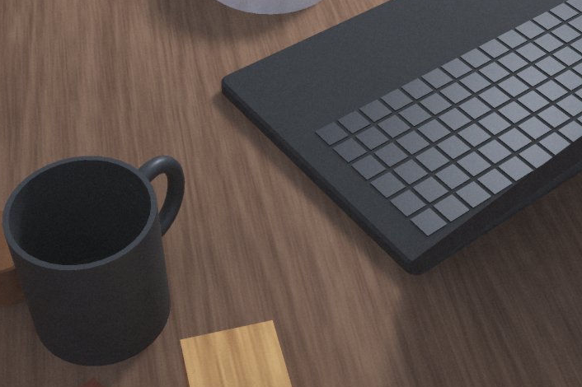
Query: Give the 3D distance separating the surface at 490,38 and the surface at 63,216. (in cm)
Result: 34.5 cm
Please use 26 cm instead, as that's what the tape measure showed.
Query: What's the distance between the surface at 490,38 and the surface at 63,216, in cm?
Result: 26 cm
